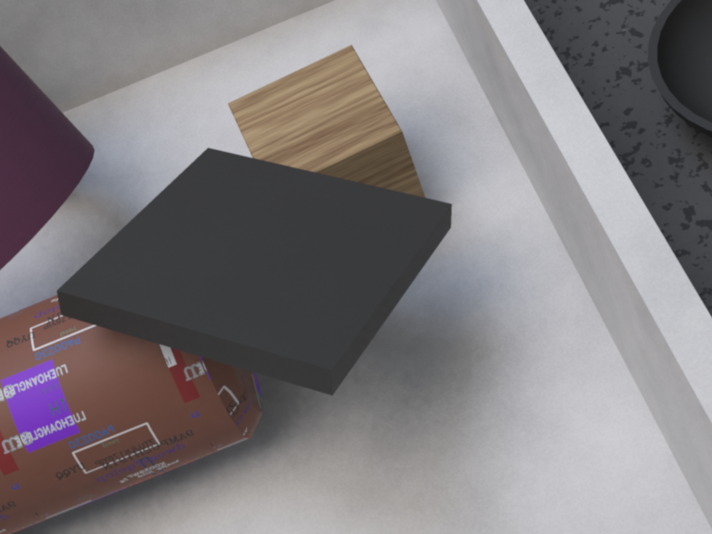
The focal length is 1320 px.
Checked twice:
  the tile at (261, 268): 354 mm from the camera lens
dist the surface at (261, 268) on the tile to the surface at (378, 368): 69 mm
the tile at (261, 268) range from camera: 354 mm
